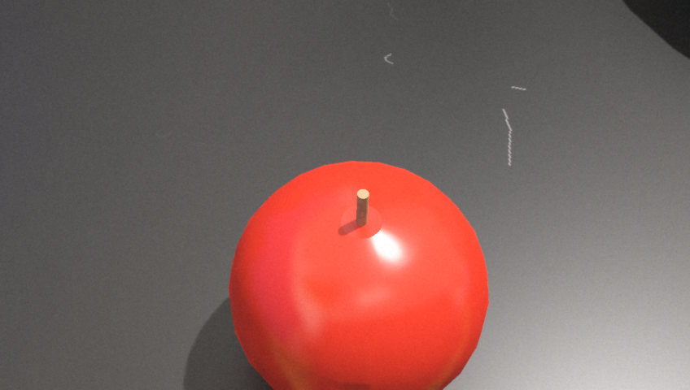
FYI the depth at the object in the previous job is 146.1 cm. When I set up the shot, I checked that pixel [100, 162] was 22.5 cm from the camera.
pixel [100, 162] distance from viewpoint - 22.5 cm
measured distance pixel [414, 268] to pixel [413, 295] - 0.5 cm
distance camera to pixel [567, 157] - 22.8 cm
